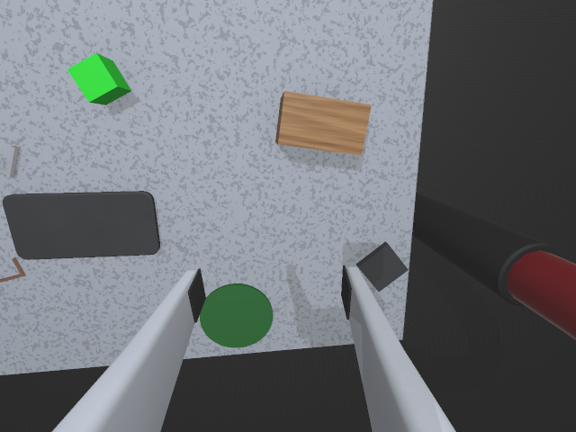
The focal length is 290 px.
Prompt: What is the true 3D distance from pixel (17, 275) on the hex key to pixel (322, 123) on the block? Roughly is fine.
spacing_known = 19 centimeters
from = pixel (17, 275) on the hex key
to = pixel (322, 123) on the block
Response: Pixel (17, 275) on the hex key and pixel (322, 123) on the block are 19 centimeters apart.

